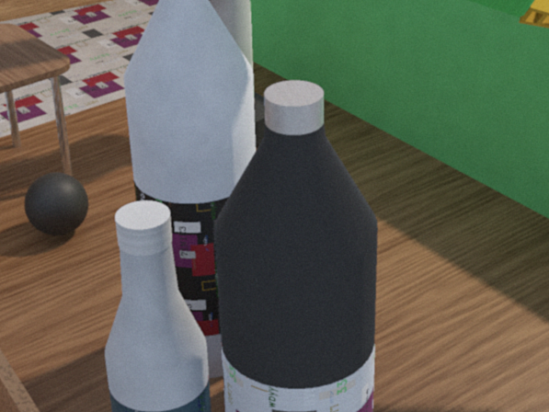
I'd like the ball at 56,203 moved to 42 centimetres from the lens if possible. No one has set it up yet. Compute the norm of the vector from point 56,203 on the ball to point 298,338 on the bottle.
46.1 centimetres
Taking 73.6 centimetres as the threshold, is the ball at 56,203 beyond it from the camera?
yes
